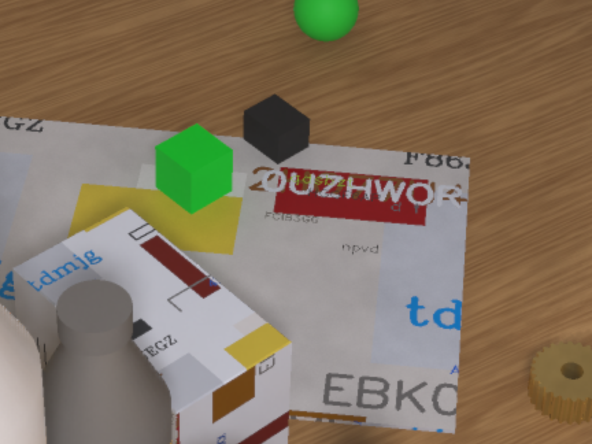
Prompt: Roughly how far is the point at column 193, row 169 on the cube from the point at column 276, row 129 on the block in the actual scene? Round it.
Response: Around 6 centimeters

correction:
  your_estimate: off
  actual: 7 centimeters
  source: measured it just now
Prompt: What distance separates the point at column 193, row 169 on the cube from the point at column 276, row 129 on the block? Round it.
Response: 7 centimeters

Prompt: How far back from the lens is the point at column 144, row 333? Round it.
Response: Around 105 centimeters

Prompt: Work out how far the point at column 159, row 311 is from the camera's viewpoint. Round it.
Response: Around 106 centimeters

